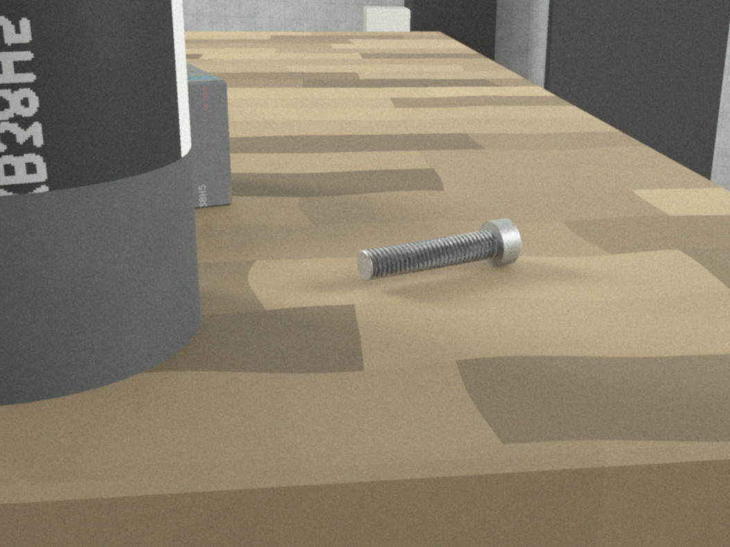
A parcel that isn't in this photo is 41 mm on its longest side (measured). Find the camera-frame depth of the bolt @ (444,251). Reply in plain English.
The depth is 245 mm.

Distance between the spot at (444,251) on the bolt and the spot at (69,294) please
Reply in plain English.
That's roughly 100 mm.

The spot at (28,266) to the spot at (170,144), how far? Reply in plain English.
Roughly 37 mm.

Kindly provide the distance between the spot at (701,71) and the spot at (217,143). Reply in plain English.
They're about 2353 mm apart.

